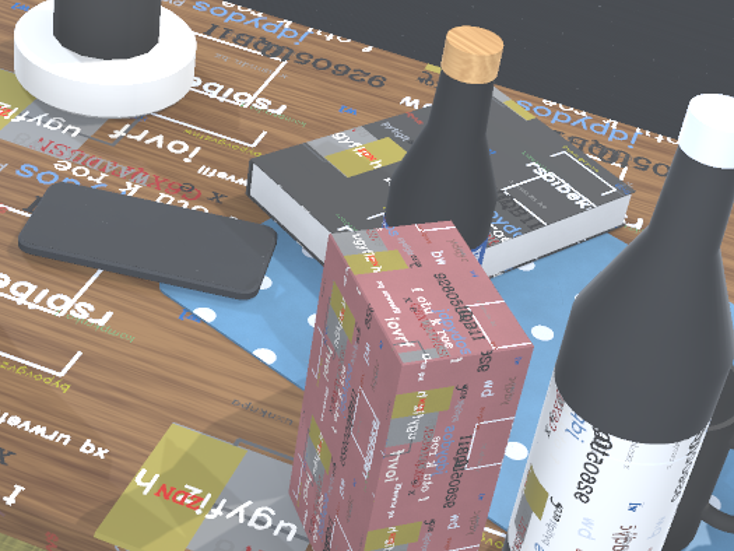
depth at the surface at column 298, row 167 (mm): 1021
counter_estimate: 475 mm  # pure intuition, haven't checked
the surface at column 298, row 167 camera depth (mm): 1021
